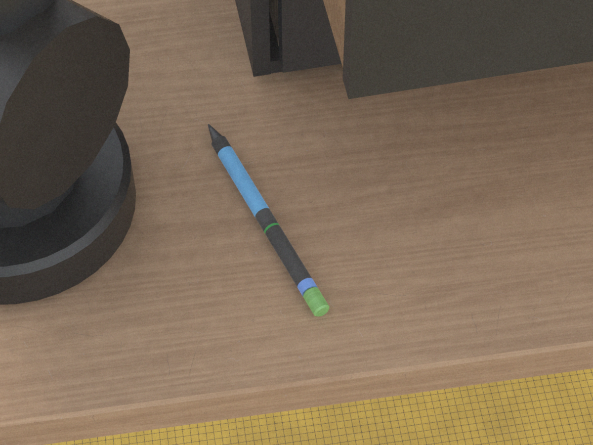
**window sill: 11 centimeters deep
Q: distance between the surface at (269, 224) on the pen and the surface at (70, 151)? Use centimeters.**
13

